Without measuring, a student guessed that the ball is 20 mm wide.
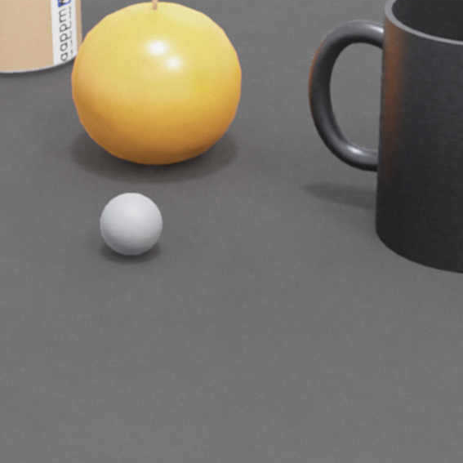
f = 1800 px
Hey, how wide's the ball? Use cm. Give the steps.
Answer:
Distance from the camera ~ 76.6 cm
Edge pixels: (100, 224), (161, 224)
Size in pixels = 161 - 100 = 61 px
True size = distance from the camera * size in pixels / focal length = 76.6 * 61 / 1800 = 2.6 cm
